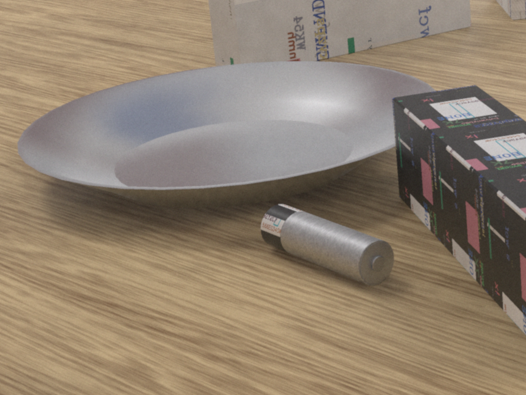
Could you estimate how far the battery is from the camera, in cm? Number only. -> 59.3
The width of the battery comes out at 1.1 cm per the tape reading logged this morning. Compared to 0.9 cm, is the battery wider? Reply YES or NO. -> YES
